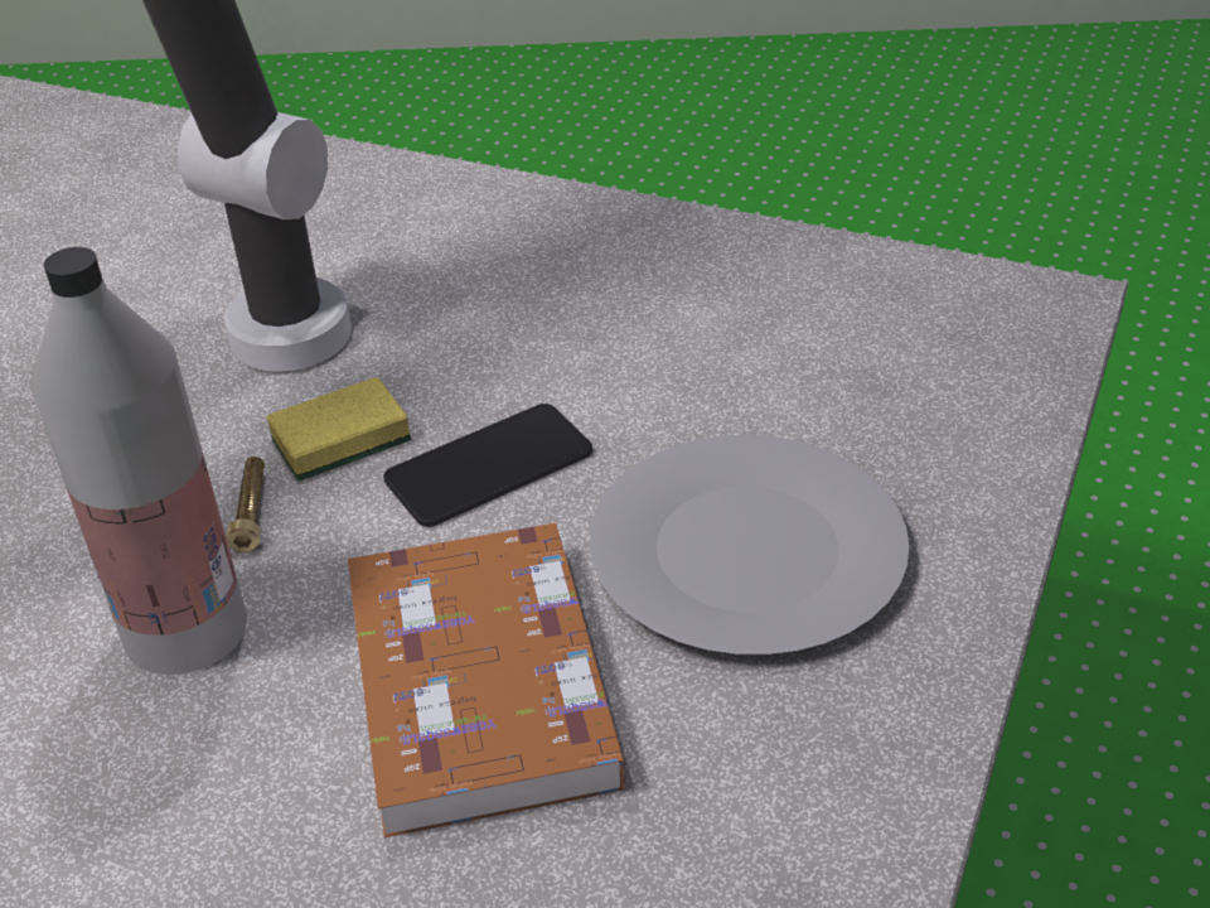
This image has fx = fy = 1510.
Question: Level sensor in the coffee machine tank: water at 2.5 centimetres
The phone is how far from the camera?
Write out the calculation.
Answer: Physical size ≈ 15.6 cm
Edge pixels: (401, 501), (572, 425)
Size in the image = √((572 - 401)² + (501 - 425)²) = 187 px
Distance from the camera = focal length · physical size / size in the image = 1510 · 15.6 / 187 = 126.0 cm
